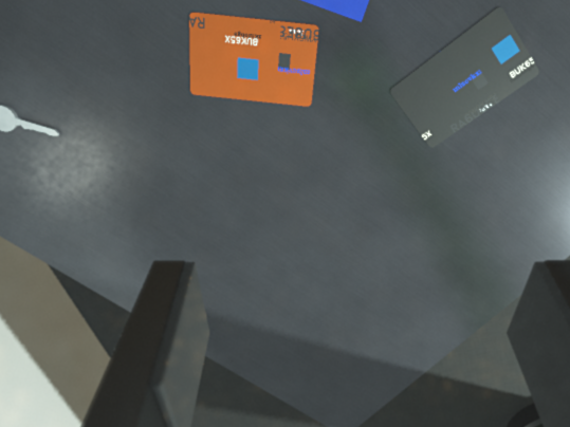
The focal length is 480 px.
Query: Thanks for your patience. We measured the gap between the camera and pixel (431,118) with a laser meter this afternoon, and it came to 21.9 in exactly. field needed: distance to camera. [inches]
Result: Pixel (431,118) sits 21.9 in from the camera.
